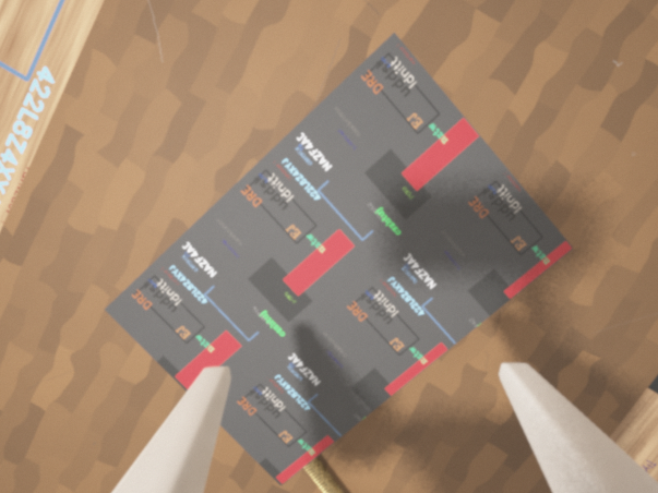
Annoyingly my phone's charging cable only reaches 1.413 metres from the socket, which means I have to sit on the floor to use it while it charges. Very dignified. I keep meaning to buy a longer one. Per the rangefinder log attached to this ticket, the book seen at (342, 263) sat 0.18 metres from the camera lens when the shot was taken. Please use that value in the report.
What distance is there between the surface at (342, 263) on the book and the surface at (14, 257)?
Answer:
0.192 metres.
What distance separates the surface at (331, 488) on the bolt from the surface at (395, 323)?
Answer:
0.114 metres.
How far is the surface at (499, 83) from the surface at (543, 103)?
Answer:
0.026 metres.
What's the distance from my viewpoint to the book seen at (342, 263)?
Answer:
0.18 metres.
